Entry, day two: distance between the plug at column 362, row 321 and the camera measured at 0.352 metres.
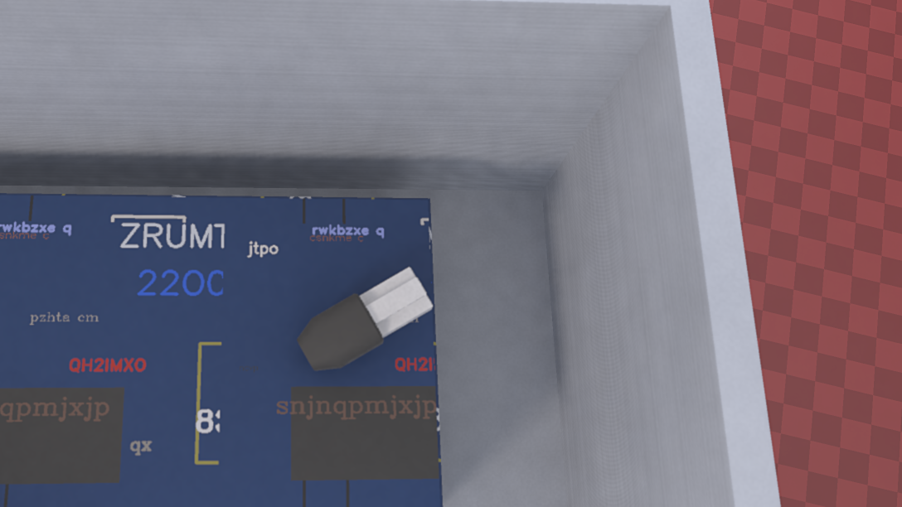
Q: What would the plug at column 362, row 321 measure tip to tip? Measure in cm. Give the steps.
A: Distance ≈ 35.2 cm, as given
Edge pixels: (305, 355), (422, 286)
Span in the image = √((422 − 305)² + (355 − 286)²) = 136 px
Focal length ≈ 1090 px
Physical span = distance × span in the image ÷ focal length = 35.2 × 136 ÷ 1090 = 4.4 cm
